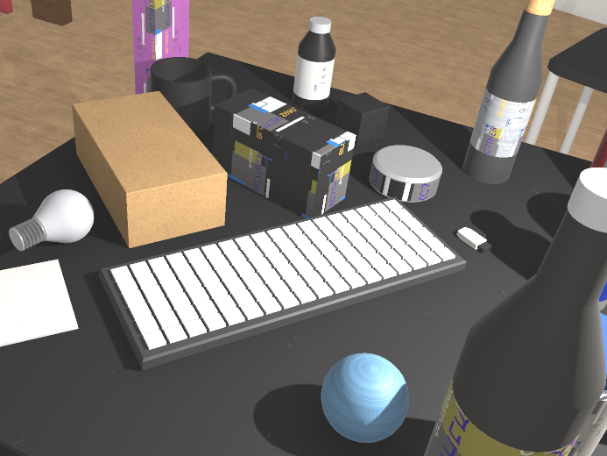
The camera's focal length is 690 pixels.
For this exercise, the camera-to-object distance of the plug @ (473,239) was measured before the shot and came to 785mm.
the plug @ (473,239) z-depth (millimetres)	785
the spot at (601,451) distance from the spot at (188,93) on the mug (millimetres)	604
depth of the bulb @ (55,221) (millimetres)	678
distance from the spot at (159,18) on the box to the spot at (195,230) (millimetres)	334
